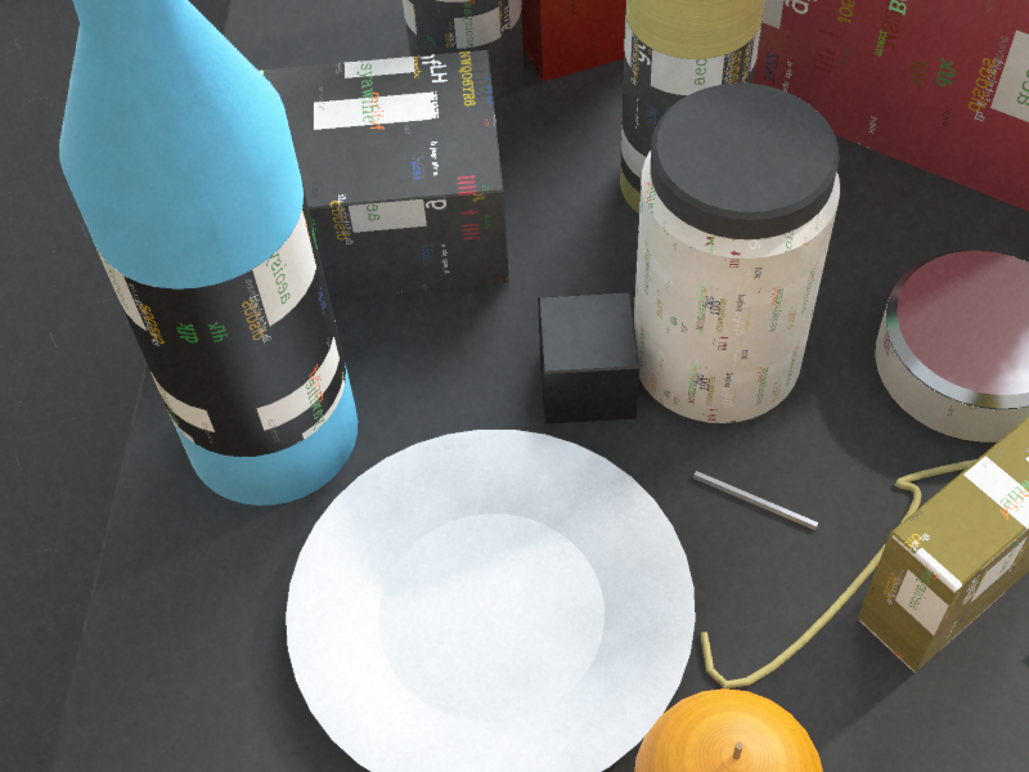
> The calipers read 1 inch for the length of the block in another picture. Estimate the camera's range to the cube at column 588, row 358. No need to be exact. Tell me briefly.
The camera is 23 inches from the cube at column 588, row 358.
